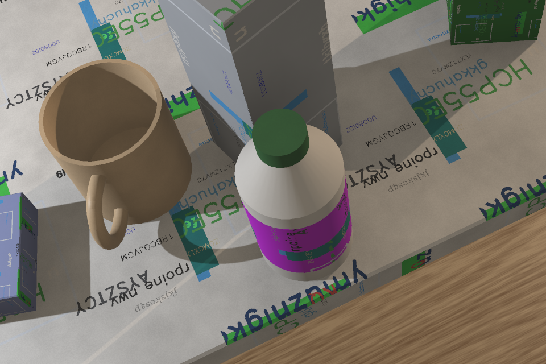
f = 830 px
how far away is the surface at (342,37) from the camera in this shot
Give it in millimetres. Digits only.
641
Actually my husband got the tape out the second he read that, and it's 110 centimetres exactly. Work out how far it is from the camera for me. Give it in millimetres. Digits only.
1100
